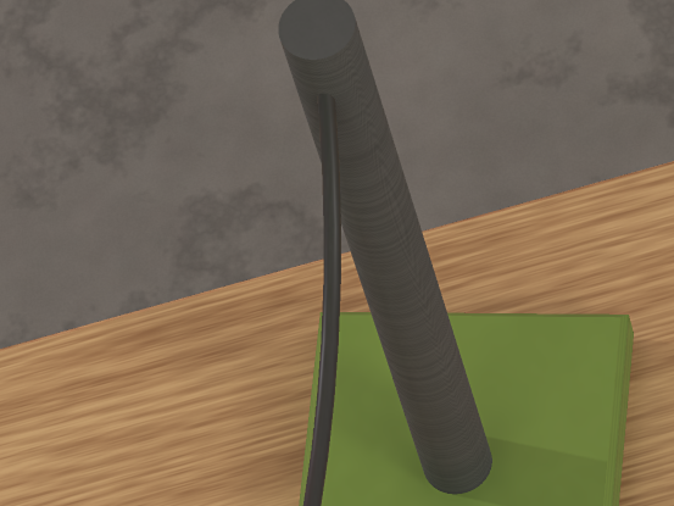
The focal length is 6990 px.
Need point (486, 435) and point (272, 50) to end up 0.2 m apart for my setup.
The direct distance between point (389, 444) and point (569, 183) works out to 1 m.
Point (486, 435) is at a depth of 1.9 m.
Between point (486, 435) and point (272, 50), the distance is 1 m.
